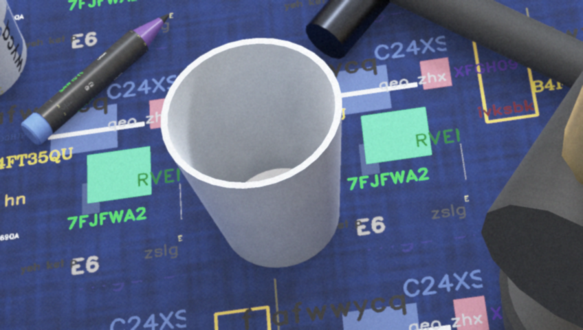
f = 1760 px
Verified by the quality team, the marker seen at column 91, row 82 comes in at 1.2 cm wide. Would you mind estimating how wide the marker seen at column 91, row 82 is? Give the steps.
Real size = 1.2 cm, as given
So the width is 1.2 cm.
